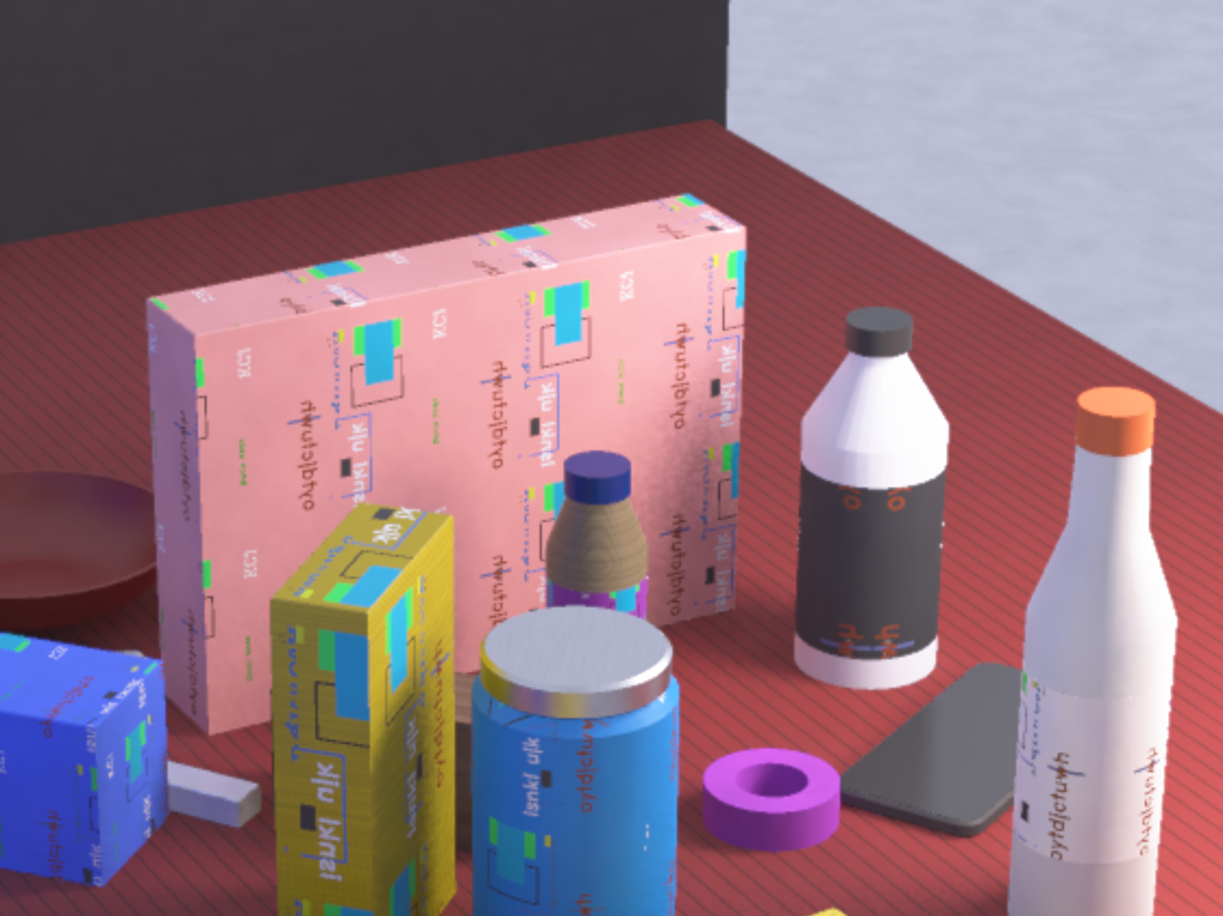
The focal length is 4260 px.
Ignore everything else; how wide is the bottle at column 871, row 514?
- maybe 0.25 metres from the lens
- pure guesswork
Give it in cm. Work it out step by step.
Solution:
Distance from the camera: about 193.4 cm
Endpoints: (799, 494), (942, 501)
Size in the image = sqrt((942 - 799)^2 + (501 - 494)^2) = 143 px
Actual size = distance from the camera * size in the image / focal length = 193.4 * 143 / 4260 = 6.5 cm
